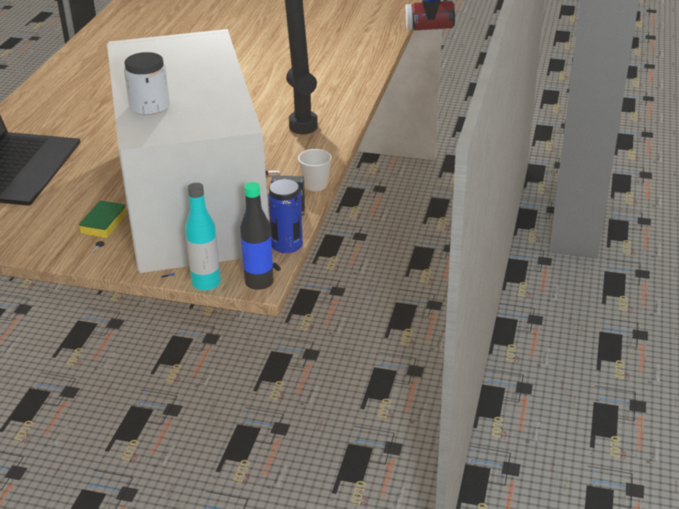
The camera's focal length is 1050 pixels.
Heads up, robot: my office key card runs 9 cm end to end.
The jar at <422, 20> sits 268 cm from the camera.
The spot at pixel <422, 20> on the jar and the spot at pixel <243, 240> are 91 cm apart.
